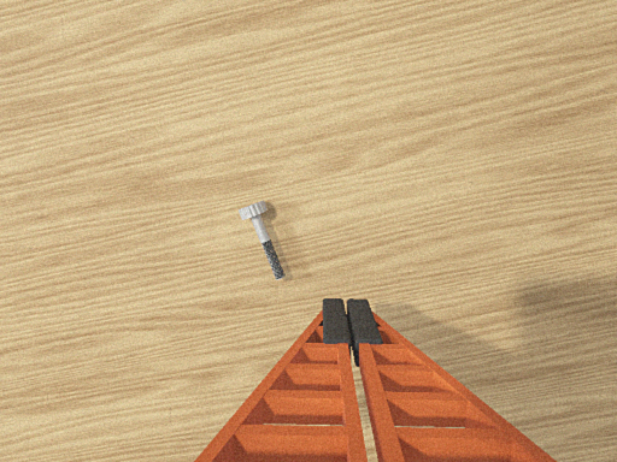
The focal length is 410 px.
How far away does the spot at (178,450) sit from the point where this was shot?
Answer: 7.9 in
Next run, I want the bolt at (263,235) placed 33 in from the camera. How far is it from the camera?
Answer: 7 in
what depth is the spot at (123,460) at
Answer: 8 in
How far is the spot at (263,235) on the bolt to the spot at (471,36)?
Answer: 4.7 in
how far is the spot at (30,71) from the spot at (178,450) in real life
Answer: 7.3 in
